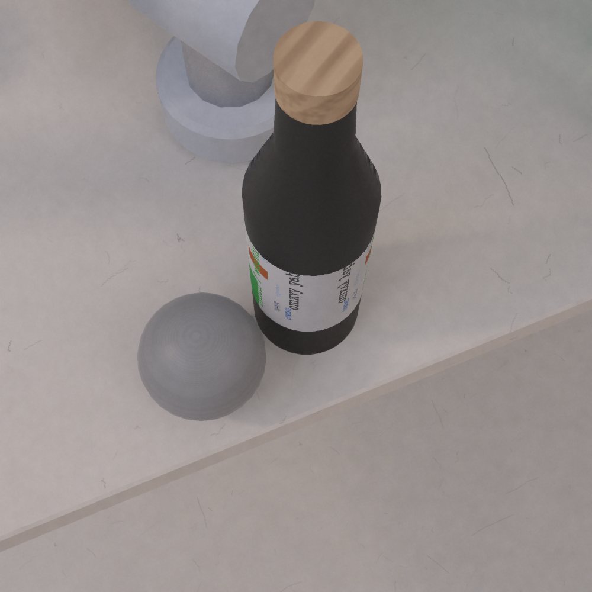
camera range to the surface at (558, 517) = 122 cm
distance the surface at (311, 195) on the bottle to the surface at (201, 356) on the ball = 12.1 cm
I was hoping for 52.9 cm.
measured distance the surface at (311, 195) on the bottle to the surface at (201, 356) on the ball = 12.1 cm
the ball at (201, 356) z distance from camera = 43.1 cm
